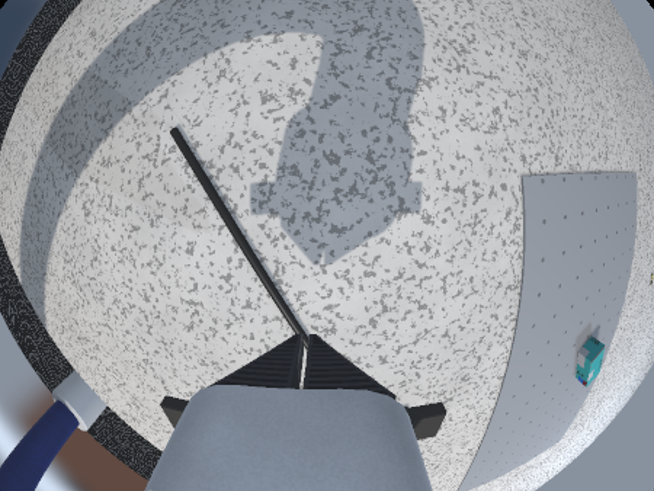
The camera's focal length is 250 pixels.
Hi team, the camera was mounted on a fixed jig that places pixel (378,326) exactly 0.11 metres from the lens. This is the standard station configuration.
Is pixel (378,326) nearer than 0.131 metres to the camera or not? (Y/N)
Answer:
Y
